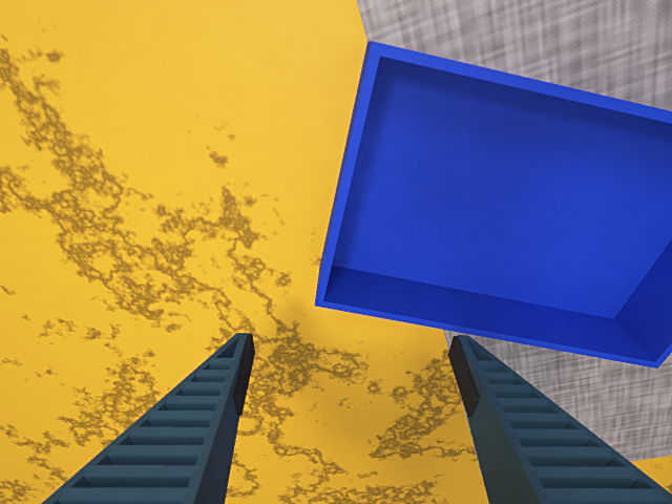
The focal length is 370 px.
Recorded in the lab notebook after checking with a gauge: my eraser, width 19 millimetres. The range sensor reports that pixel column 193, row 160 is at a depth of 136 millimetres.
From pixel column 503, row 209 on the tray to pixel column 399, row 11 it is 75 millimetres.
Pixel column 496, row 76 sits 94 millimetres from the camera.
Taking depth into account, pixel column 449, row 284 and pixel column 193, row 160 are 111 millimetres apart.
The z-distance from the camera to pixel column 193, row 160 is 136 millimetres.
